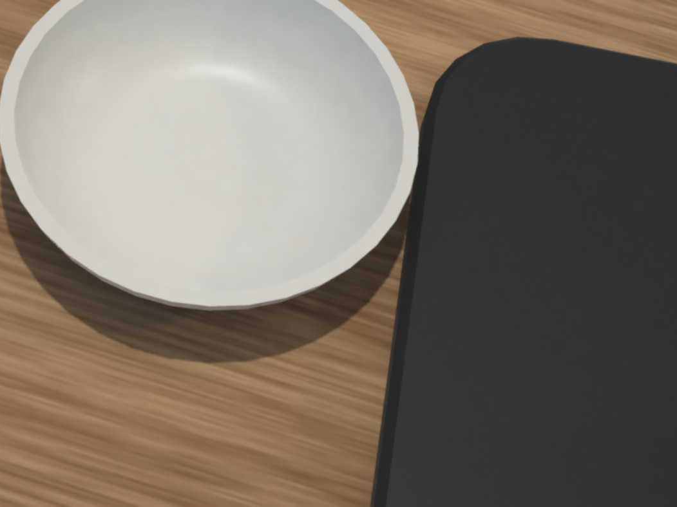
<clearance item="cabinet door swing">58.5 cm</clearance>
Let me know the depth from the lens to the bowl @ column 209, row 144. ~36.2 cm
